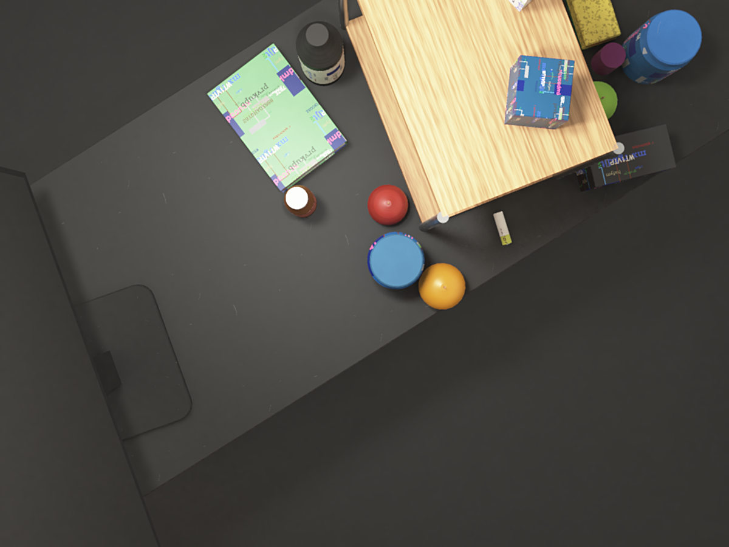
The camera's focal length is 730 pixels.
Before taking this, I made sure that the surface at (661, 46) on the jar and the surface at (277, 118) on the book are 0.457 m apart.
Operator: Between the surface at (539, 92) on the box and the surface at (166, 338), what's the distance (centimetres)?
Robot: 55 cm
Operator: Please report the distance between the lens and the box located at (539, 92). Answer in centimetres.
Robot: 65.2 cm
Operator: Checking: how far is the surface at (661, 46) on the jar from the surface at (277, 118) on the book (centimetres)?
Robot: 45.7 cm
